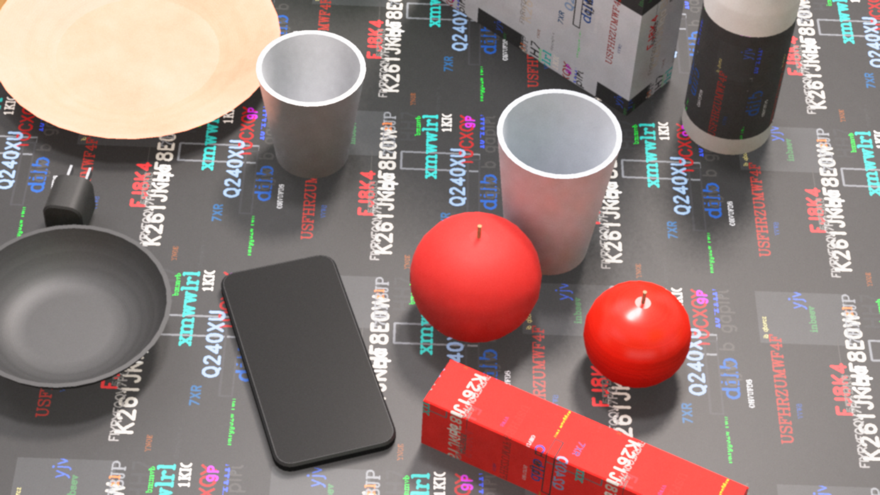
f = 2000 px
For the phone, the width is 0.08 metres.
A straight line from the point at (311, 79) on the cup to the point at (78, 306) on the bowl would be 0.23 metres long.
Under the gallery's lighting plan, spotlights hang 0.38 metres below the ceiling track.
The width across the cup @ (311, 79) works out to 0.06 metres.
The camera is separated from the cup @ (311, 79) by 1.36 metres.
